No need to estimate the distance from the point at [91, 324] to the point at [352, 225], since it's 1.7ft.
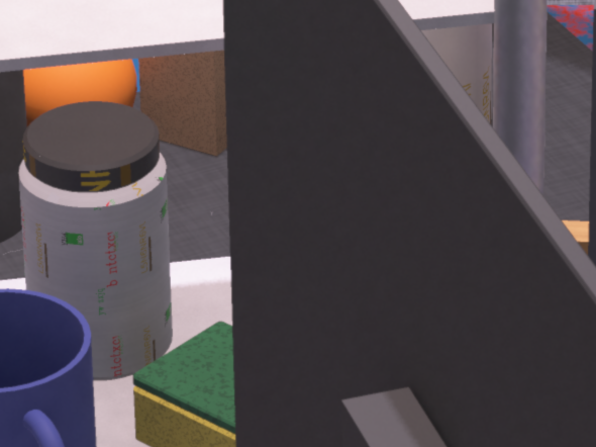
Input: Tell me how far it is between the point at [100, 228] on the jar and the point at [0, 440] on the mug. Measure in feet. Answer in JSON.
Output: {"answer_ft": 0.5}
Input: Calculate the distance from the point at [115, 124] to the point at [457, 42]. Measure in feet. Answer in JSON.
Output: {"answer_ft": 0.9}
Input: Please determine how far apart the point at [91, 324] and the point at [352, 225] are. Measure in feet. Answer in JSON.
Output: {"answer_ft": 1.7}
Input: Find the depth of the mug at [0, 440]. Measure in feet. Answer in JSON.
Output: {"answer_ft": 6.7}
